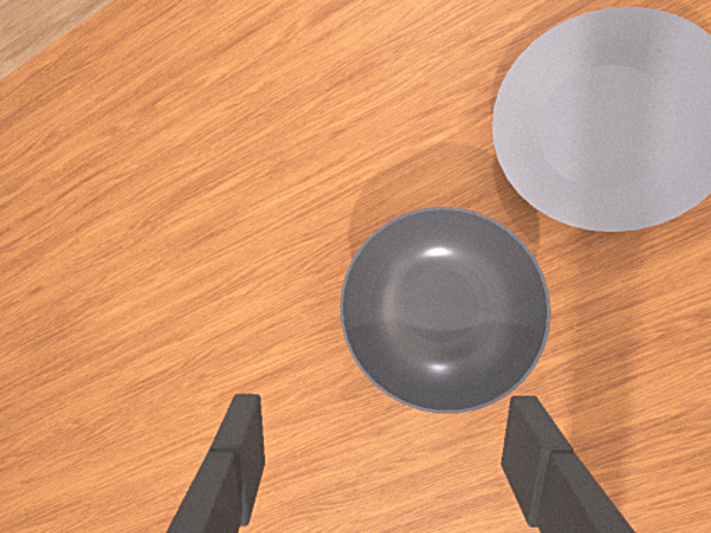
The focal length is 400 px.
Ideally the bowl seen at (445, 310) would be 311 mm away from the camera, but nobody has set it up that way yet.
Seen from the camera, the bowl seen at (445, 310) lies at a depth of 413 mm.
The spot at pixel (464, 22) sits 427 mm from the camera.
